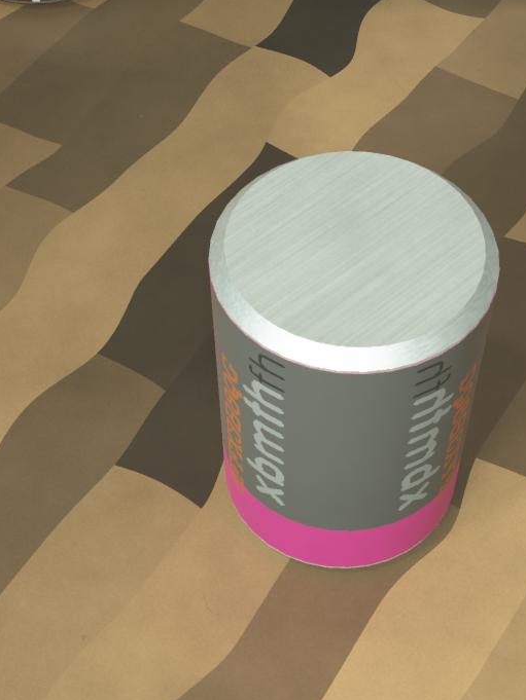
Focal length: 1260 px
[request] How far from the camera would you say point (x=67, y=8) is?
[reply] 548 millimetres
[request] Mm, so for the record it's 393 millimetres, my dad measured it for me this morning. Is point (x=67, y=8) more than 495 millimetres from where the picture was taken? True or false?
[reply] false
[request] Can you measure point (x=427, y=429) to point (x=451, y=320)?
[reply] 27 millimetres
